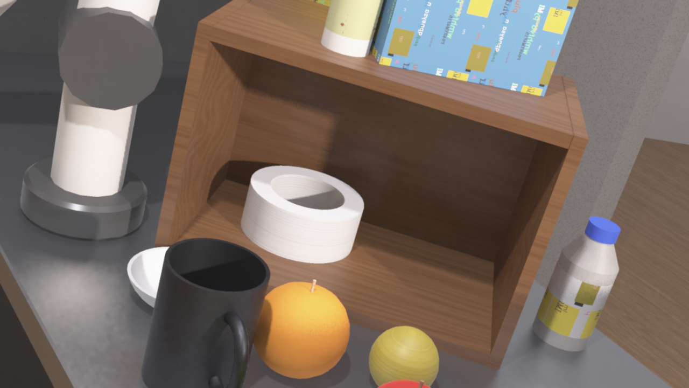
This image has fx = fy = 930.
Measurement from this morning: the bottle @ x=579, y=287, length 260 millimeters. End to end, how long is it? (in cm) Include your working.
True span = 26.0 cm (from the question)
So the length is 26.0 cm.
